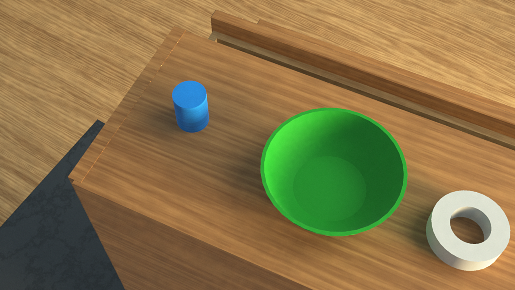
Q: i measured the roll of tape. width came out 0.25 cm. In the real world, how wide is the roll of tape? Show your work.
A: 0.25 cm can't be right, so I'll go by the picture.
Distance ~ 50.1 cm
Edge pixels: (432, 211), (503, 250)
Span in pixels = sqrt((503 - 432)**2 + (250 - 211)**2) = 81 px
Focal length ~ 650 px
Real span = distance * span in pixels / focal length = 50.1 * 81 / 650 = 6.2 cm
